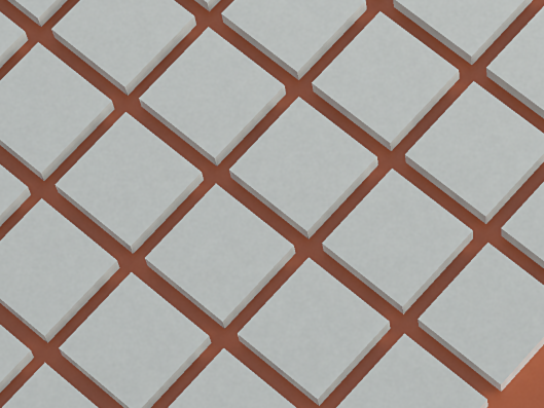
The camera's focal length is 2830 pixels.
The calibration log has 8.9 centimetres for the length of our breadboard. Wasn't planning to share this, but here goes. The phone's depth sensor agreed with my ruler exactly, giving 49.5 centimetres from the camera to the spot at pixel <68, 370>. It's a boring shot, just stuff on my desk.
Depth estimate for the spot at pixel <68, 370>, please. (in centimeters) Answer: 49.5 centimetres.
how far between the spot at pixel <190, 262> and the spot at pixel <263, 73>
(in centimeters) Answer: Around 3.9 centimetres.
